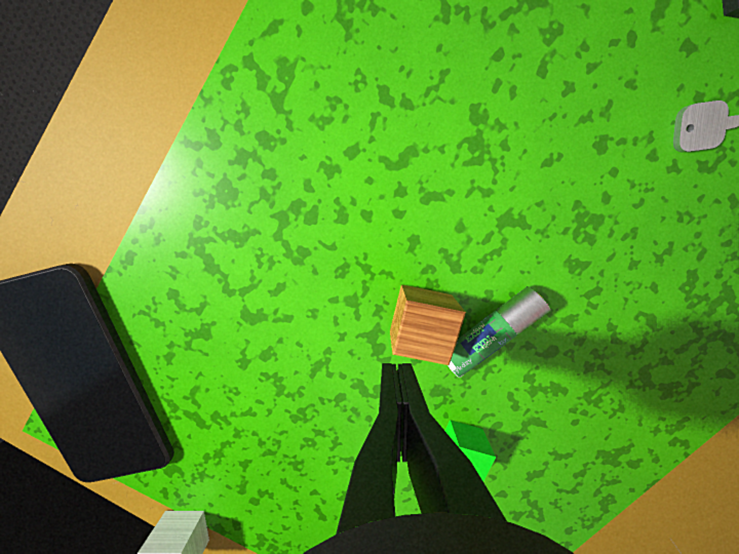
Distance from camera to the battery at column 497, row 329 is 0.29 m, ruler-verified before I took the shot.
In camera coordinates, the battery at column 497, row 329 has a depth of 0.29 m.
